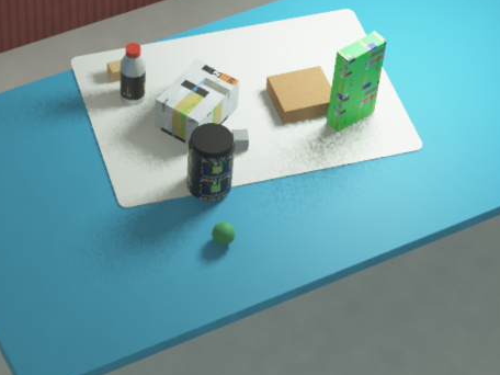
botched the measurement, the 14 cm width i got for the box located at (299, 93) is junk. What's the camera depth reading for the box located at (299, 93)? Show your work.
True span ≈ 11.7 cm
Endpoints: (272, 100), (330, 88)
Span in the image = √((330 - 272)² + (100 - 88)²) = 59 px
Focal length ≈ 1630 px
Distance from the camera = focal length · true span / span in the image = 1630 · 11.7 / 59 = 323.2 cm
